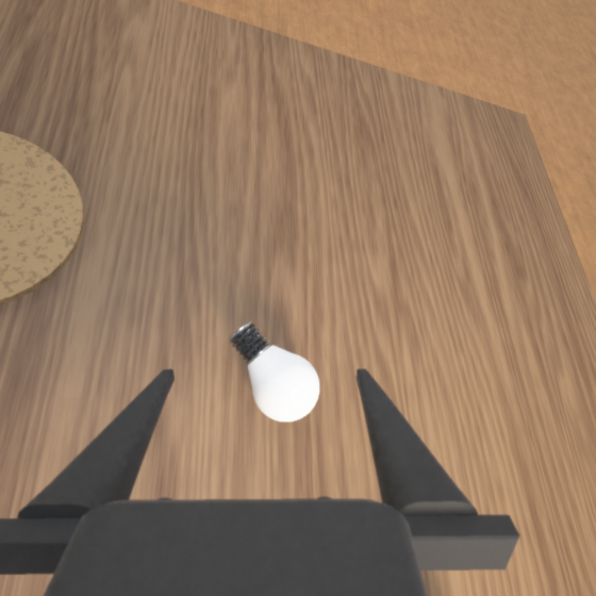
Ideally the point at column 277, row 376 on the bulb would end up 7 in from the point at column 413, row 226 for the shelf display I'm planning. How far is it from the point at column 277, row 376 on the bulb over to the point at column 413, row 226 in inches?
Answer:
Somewhere around 6 in.
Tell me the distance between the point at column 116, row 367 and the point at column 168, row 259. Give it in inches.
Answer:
approx 2 in
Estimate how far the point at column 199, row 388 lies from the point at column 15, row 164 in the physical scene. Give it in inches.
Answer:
I get 5 in.
